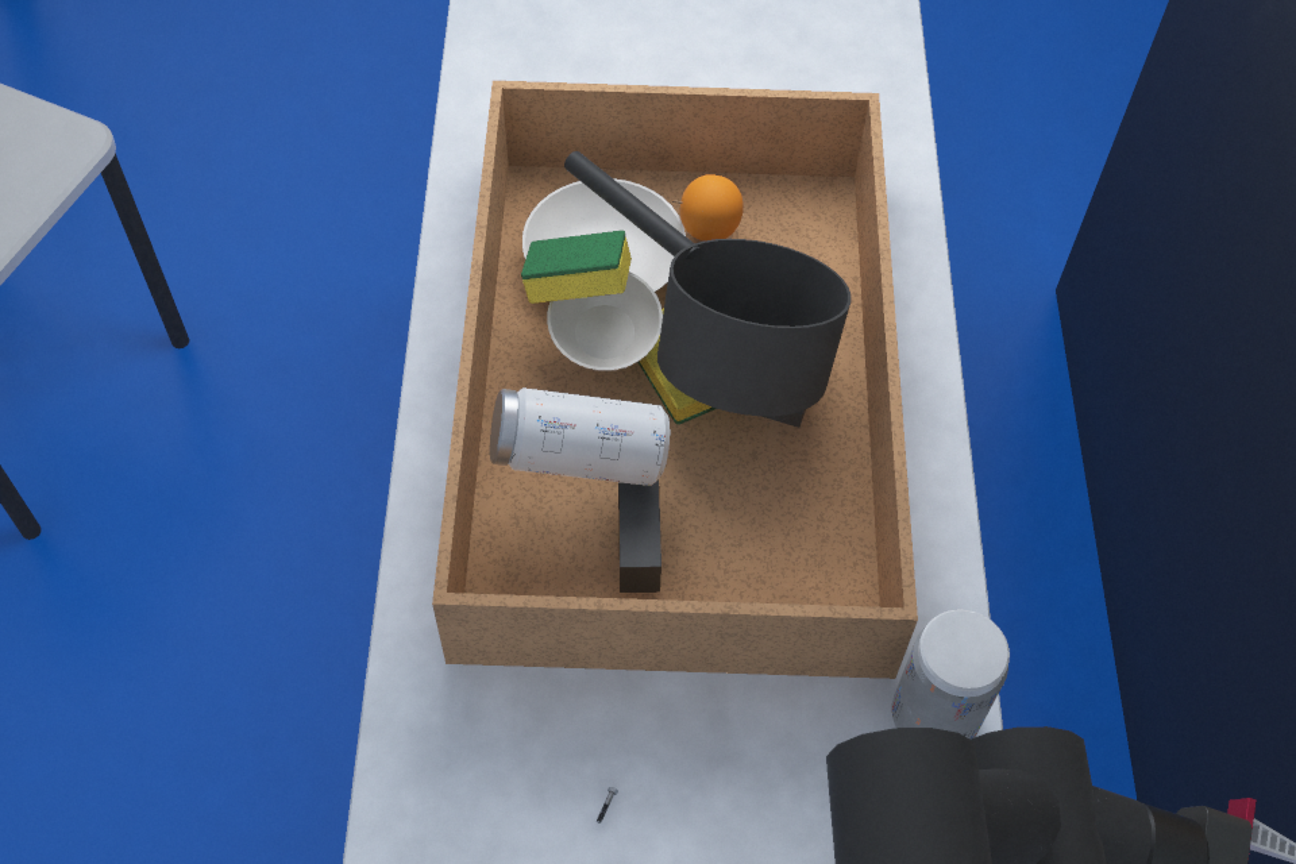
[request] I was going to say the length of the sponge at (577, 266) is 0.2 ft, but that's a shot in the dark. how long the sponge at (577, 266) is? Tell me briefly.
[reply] Roughly 0.3 ft at its longest.
